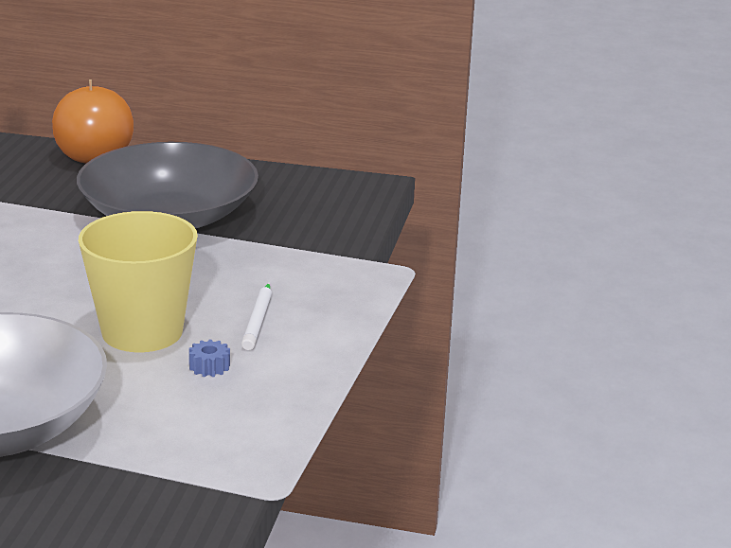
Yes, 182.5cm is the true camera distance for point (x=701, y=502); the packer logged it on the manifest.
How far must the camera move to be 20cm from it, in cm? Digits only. 162.5
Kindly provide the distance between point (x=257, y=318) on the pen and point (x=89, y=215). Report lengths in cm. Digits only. 23.5
